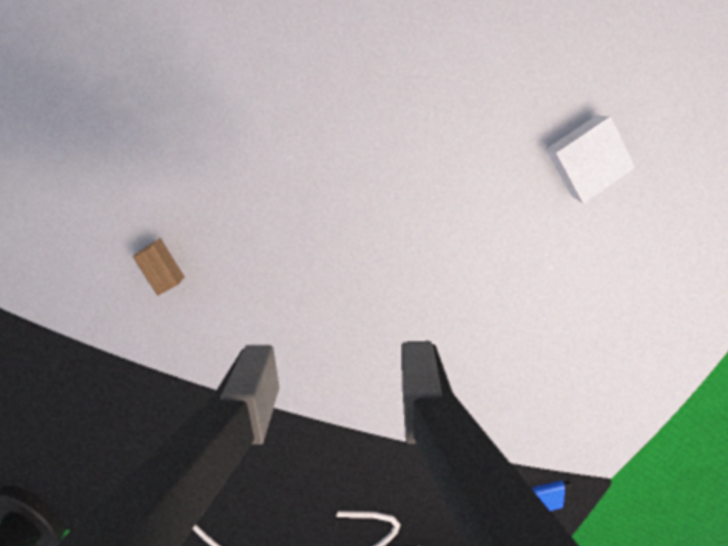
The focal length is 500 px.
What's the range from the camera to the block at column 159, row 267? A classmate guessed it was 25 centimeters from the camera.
31.3 centimeters
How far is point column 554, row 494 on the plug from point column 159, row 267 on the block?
37.6 centimeters
